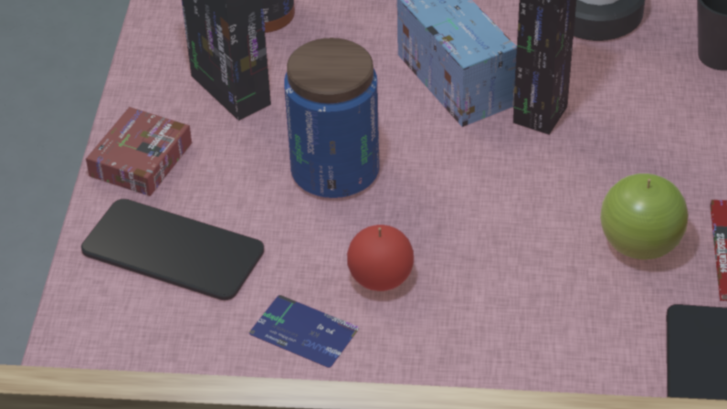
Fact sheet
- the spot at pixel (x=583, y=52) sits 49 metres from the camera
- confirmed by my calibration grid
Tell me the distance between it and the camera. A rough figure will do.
49 metres can't be right. It looks like about 1.8 metres.
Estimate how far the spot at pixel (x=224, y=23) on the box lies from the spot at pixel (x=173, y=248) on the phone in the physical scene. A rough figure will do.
0.2 metres
